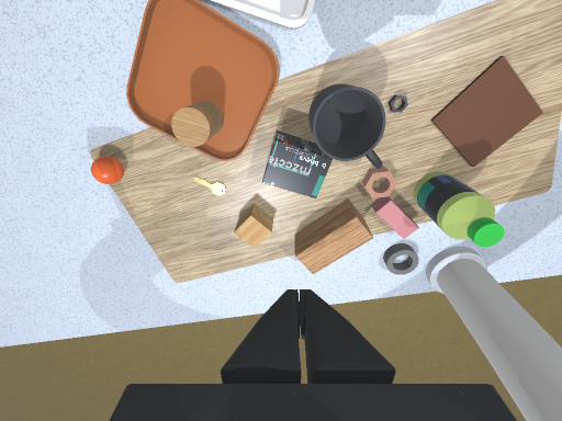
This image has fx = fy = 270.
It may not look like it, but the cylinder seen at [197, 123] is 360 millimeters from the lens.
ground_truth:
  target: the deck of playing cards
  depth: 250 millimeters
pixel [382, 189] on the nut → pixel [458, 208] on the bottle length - 126 millimeters
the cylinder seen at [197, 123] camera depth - 360 millimeters
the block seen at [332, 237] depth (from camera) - 454 millimeters
